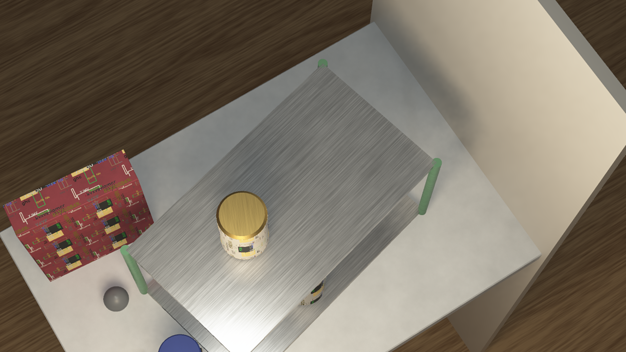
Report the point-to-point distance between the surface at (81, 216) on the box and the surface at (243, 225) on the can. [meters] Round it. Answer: approx. 0.3 m
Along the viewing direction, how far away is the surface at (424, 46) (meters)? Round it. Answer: approx. 2 m
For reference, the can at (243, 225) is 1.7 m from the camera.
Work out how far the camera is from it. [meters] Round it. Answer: 1.7 m
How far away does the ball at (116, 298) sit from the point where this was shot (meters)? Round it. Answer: approx. 2 m
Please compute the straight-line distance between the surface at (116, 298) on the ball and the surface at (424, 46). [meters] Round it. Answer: approx. 0.7 m
